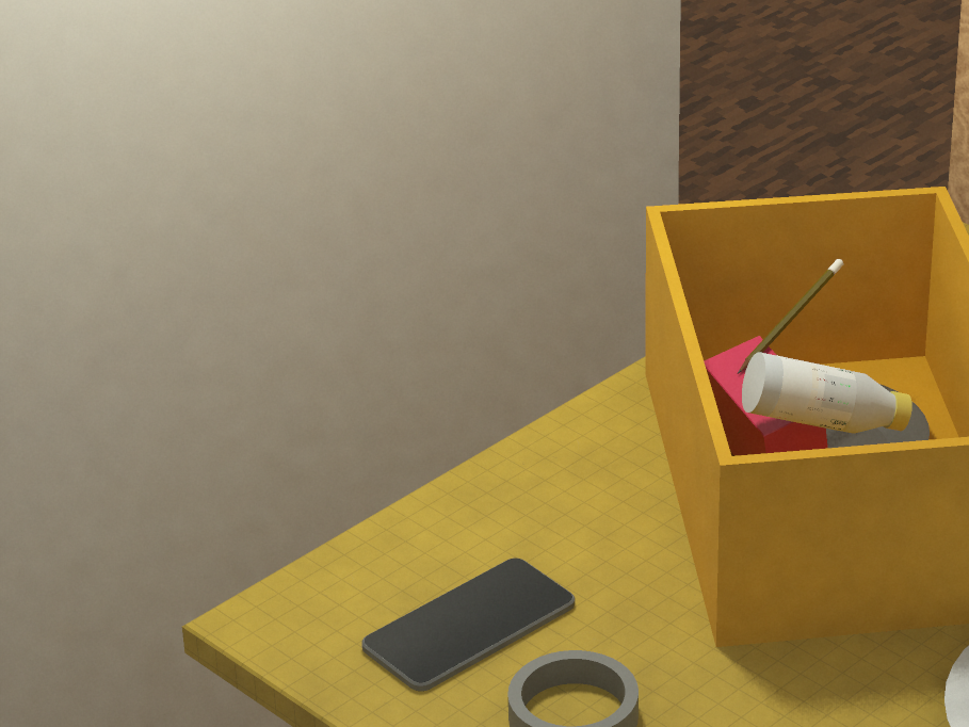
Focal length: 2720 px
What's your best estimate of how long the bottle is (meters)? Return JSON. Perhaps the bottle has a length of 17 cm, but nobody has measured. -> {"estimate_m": 0.14}
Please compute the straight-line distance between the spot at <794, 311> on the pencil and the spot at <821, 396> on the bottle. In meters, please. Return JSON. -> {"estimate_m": 0.14}
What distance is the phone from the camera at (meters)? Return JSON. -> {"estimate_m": 2.08}
